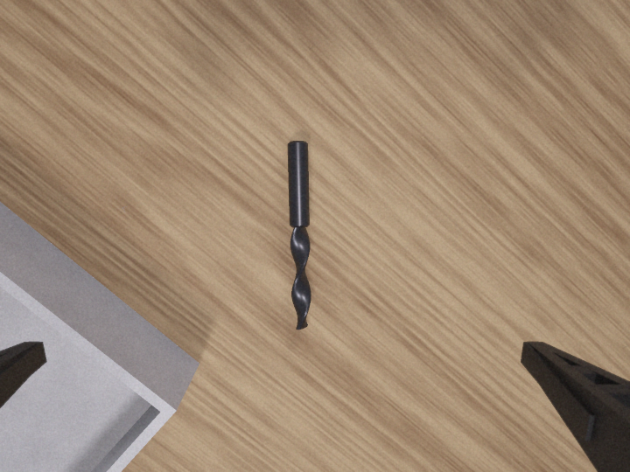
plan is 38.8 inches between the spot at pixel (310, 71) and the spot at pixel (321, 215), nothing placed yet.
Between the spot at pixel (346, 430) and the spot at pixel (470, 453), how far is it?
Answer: 2.9 inches
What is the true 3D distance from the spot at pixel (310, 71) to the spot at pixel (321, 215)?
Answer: 2.9 inches
